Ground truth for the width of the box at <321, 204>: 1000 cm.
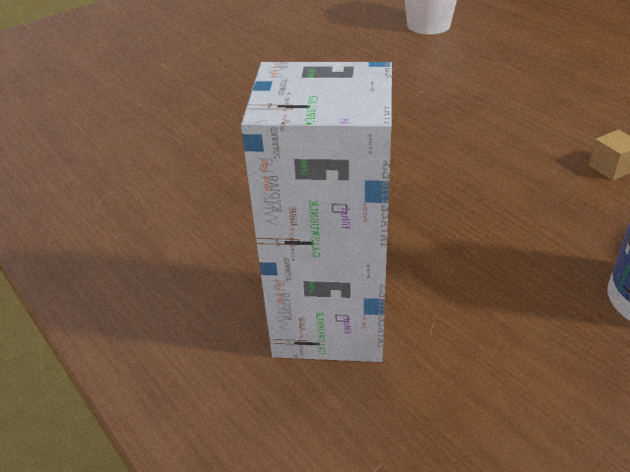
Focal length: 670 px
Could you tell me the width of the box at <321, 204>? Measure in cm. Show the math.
1000 cm can't be right, so I'll go by the picture.
Distance from the camera: about 37.8 cm
Opposite edges: (253, 211), (387, 211)
Size in the image = 387 - 253 = 134 px
True size = distance from the camera * size in the image / focal length = 37.8 * 134 / 670 = 7.6 cm
